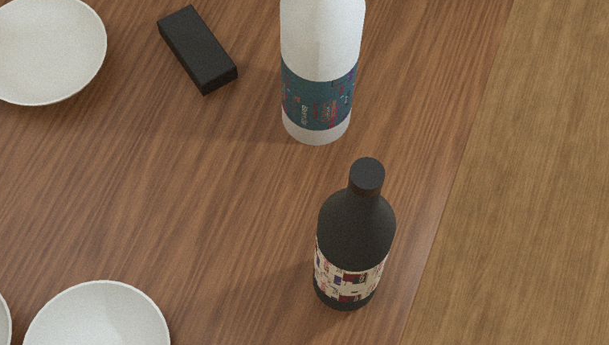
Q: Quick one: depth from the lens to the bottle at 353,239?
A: Around 741 mm
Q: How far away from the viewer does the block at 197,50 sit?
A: Around 1039 mm
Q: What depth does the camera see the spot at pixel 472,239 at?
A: Around 1825 mm
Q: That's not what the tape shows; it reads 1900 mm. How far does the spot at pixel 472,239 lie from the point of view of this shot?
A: 1900 mm
